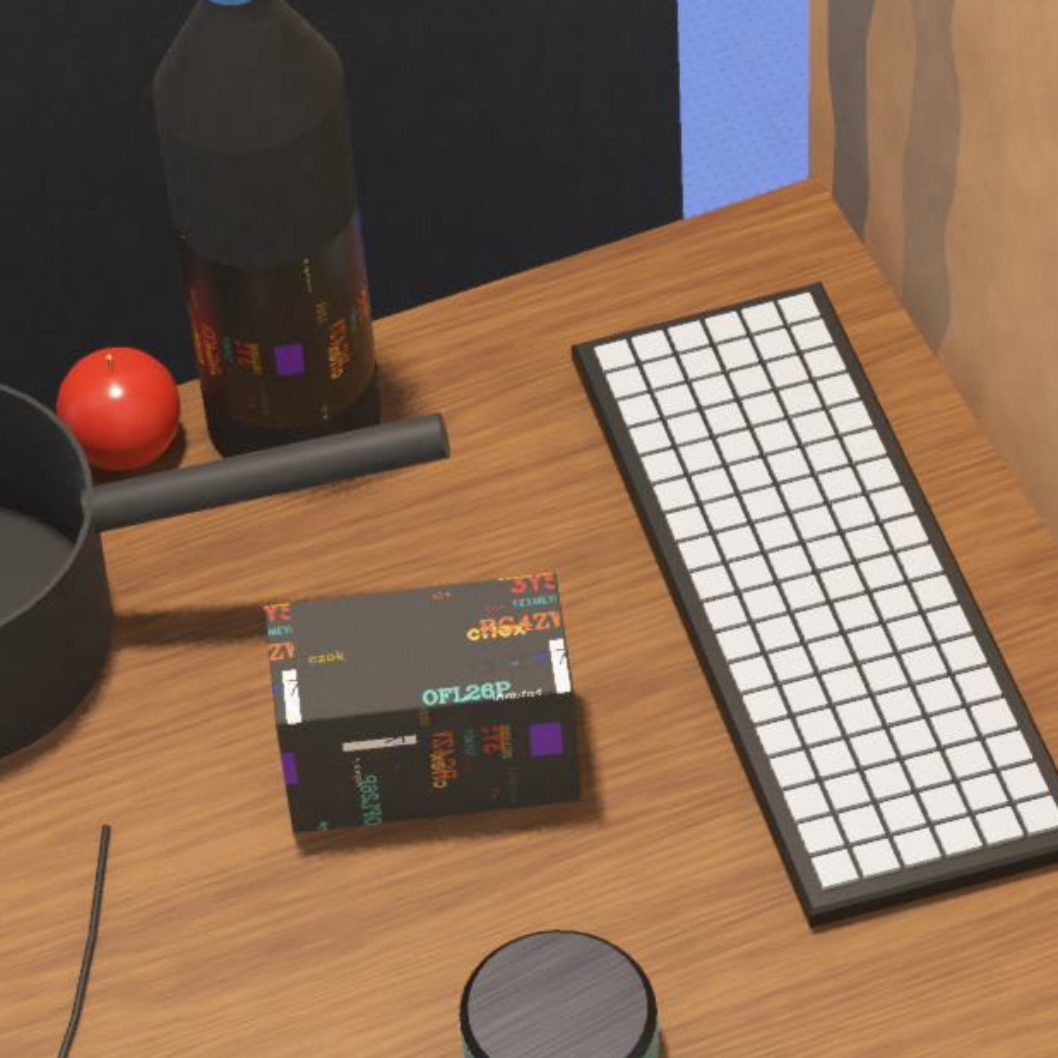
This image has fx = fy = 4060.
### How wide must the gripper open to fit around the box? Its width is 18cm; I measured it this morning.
18cm

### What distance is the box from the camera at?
246cm

